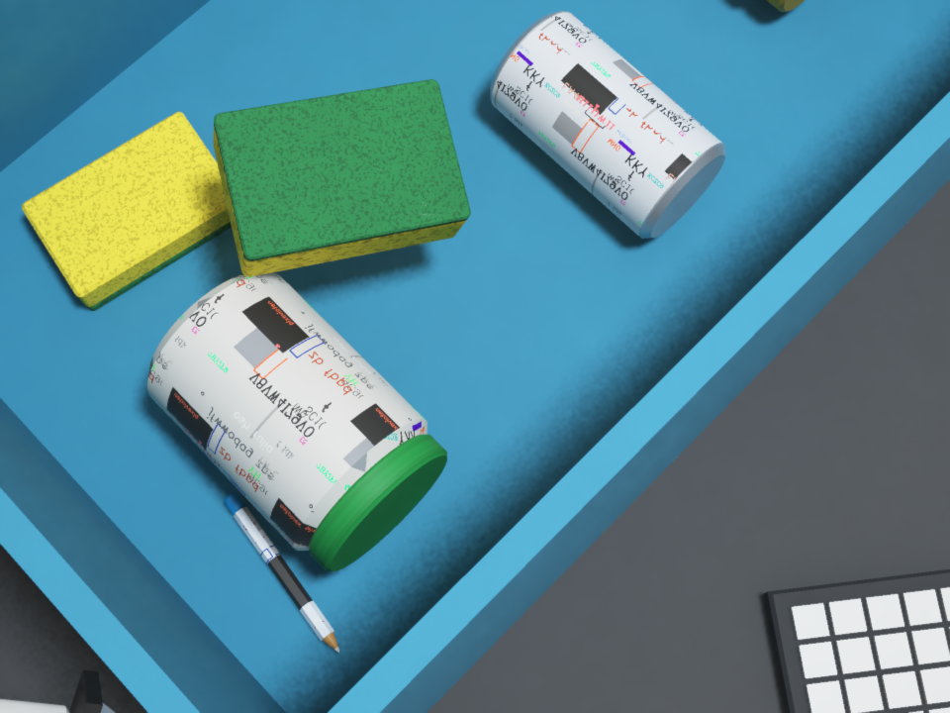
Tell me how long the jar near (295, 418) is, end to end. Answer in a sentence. The true length of the jar near (295, 418), not its pixel size, is 5.9 in.
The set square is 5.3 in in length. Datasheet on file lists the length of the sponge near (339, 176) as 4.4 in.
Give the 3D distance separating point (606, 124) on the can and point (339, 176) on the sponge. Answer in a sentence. The straight-line distance between point (606, 124) on the can and point (339, 176) on the sponge is 5.9 in.
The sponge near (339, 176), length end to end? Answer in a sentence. Along its longest axis, the sponge near (339, 176) measures 4.4 in.
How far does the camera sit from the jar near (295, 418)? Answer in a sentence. The camera sees the jar near (295, 418) at a depth of 22.6 in.
